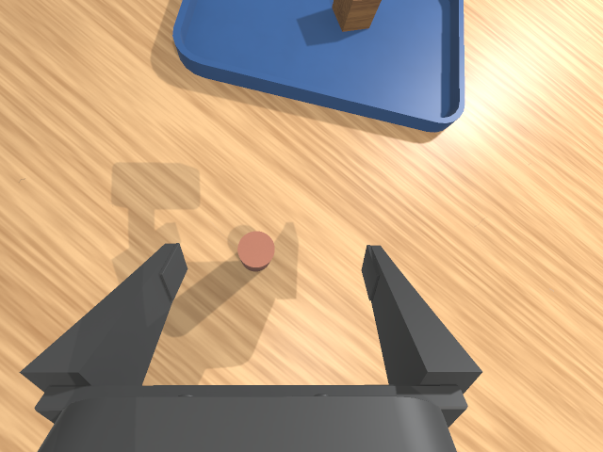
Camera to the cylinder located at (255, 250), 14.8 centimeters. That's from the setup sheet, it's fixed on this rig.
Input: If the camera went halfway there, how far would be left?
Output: 7.4 centimeters
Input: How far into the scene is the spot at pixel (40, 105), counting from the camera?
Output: 18.1 centimeters
